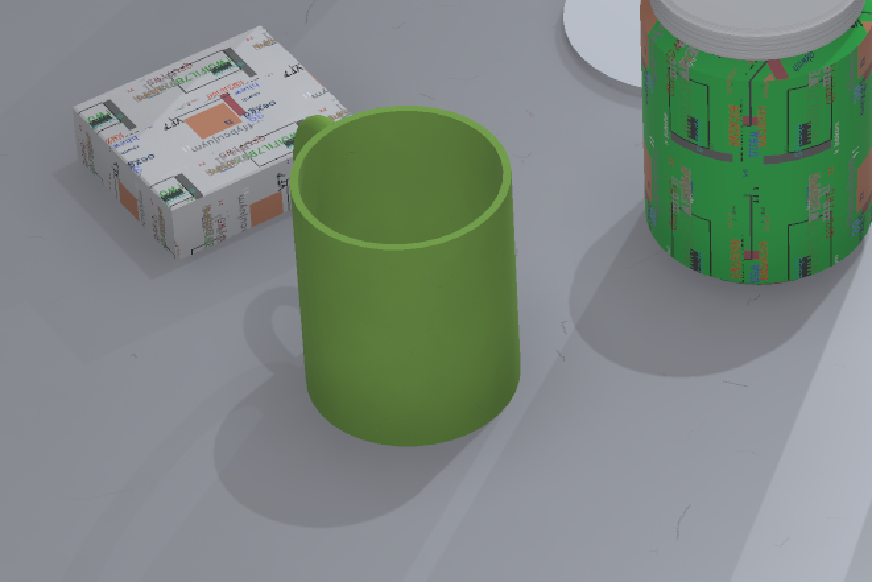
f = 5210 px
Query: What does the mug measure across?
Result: 0.08 m
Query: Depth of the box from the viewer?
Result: 1.99 m
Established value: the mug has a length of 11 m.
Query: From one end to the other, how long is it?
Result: I think there's been a mix-up: it looks like 0.12 m, not 11 m.
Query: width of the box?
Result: 0.09 m
